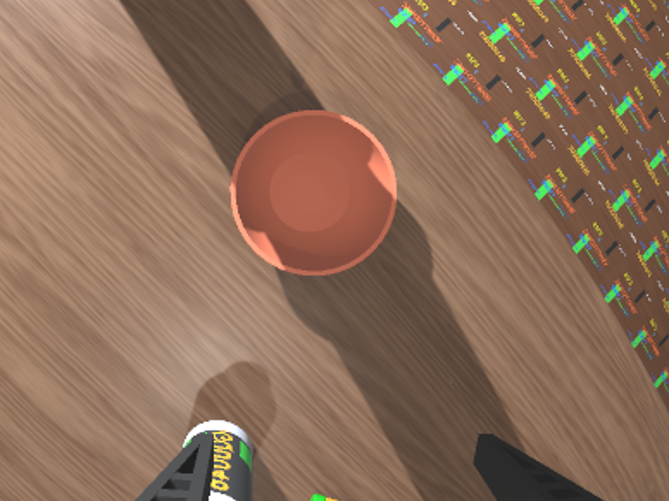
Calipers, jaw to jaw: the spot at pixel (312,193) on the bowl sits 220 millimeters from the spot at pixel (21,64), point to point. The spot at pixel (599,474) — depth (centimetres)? ~42.3 cm.
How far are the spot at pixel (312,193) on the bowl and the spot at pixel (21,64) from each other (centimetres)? 22 cm.
